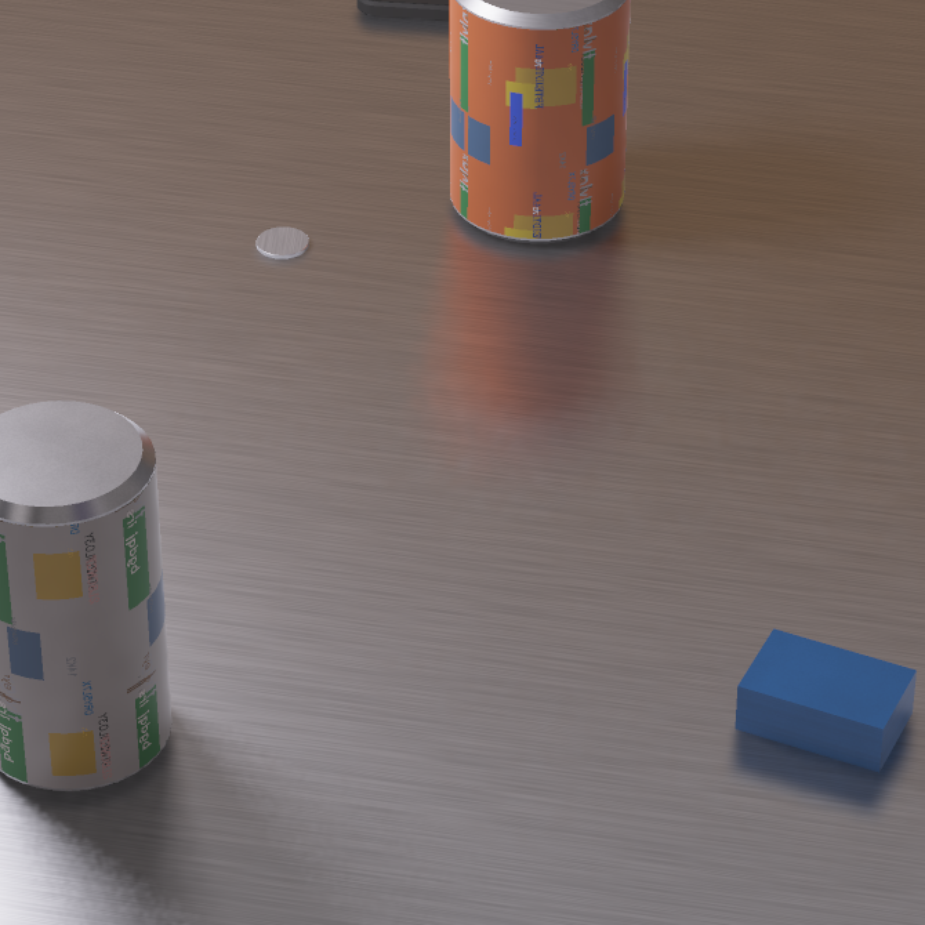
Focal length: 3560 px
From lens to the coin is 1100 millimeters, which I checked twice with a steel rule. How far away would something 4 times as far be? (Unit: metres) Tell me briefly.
That comes to 4.4 metres.
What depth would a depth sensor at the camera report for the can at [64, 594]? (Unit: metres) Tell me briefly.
0.857 metres.
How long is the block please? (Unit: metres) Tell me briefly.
0.043 metres.
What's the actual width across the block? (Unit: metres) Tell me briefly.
0.029 metres wide.
